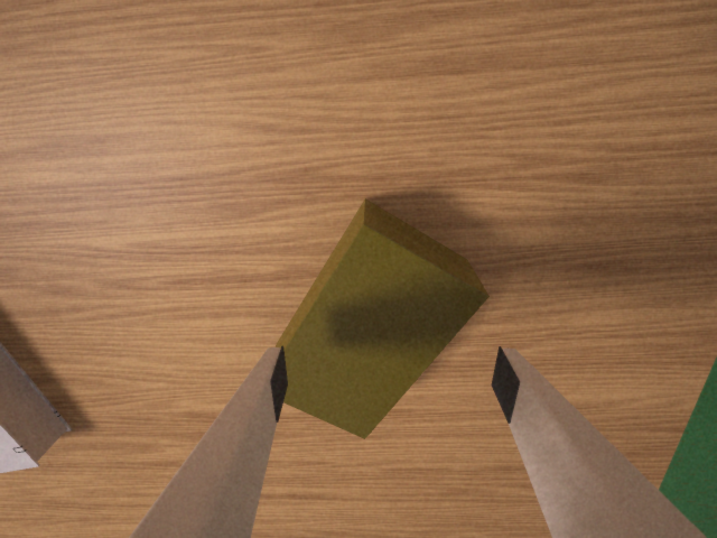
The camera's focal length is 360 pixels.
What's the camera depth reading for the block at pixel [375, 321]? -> ~147 millimetres
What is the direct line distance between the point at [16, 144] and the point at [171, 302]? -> ~94 millimetres
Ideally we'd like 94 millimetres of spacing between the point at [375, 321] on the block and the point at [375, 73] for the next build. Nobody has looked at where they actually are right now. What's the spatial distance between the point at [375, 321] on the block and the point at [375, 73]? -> ~98 millimetres
